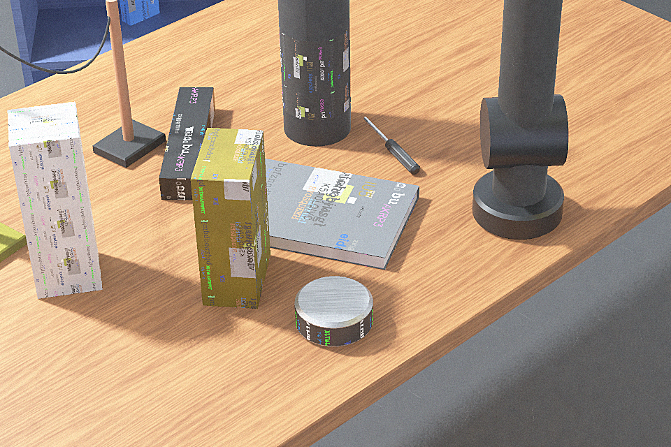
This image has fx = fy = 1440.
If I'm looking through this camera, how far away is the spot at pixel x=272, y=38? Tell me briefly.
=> Maybe 2.06 m.
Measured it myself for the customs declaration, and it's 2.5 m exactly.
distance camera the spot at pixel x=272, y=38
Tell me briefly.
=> You said it's 2.5 m.
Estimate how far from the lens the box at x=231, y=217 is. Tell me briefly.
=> The depth is 1.84 m.
